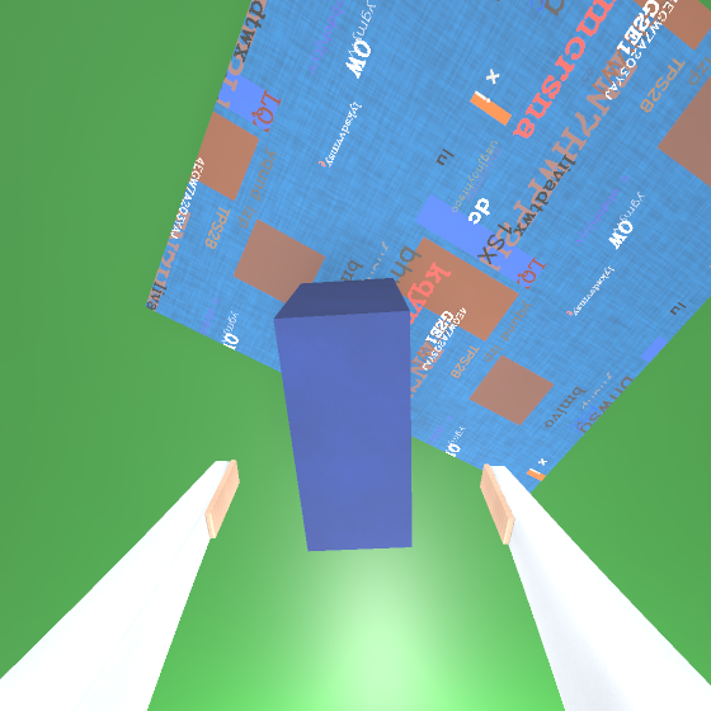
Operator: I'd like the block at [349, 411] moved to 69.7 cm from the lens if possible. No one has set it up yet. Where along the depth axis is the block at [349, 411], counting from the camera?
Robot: Estimated at 16.5 cm.
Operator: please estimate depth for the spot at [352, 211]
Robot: Maybe 20.6 cm.
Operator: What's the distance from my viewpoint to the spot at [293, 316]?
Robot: Its depth is about 15.1 cm.
